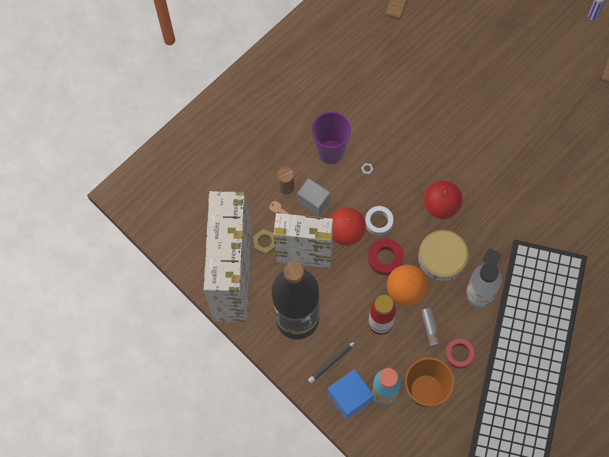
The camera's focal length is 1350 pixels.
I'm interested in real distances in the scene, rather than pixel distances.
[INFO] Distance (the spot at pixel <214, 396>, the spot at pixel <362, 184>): 0.86 metres.
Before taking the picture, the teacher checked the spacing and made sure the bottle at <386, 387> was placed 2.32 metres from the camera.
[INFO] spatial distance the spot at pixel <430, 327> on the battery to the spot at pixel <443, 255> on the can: 0.14 metres.
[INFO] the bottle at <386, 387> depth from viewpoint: 2.32 metres.
